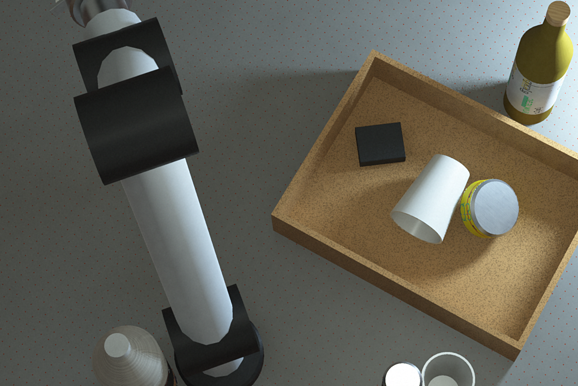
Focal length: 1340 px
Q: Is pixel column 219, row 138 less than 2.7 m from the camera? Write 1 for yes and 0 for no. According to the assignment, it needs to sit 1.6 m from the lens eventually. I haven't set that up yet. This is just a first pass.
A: 1
